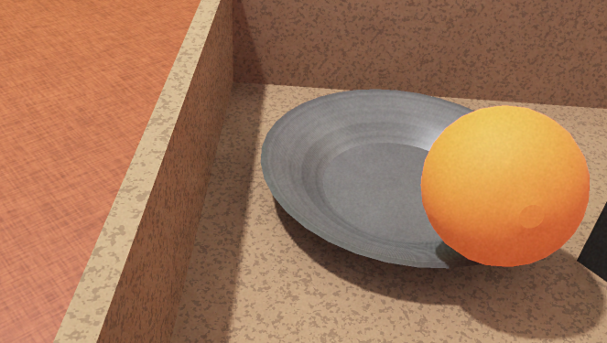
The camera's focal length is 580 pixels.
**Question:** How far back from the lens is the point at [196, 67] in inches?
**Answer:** 9.1 in.

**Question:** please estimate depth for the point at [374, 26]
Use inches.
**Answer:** 13.5 in.

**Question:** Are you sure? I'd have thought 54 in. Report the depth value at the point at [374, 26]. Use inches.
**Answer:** 13.5 in.

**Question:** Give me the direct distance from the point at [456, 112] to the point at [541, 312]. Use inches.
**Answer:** 5 in.

